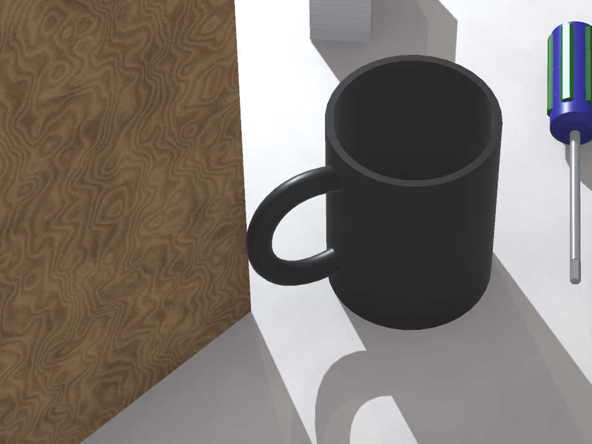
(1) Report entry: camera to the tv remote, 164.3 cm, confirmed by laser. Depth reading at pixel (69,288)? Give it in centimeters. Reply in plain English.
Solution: Pixel (69,288) is at a depth of 80.9 cm.
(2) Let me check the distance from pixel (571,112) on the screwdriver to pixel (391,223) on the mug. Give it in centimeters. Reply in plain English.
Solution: From pixel (571,112) on the screwdriver to pixel (391,223) on the mug it is 12.9 cm.
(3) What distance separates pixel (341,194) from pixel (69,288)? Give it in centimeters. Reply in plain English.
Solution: The segment joining pixel (341,194) and pixel (69,288) has a length of 11.6 cm.
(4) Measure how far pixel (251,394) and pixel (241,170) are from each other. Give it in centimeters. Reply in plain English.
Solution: Going straight from pixel (251,394) to pixel (241,170) covers 9.4 cm.
